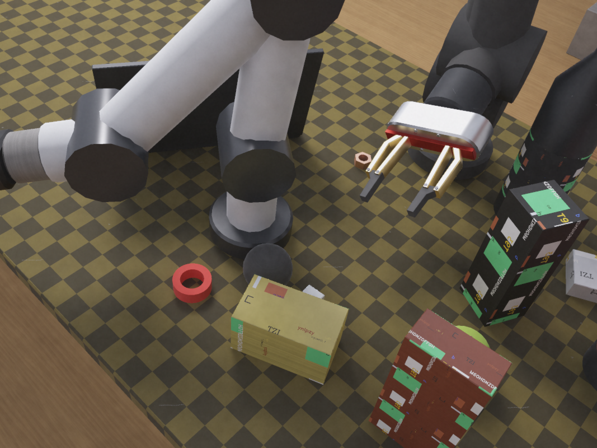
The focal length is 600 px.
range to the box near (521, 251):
70.5 cm
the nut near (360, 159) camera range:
101 cm
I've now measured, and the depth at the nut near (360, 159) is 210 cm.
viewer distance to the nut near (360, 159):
210 cm
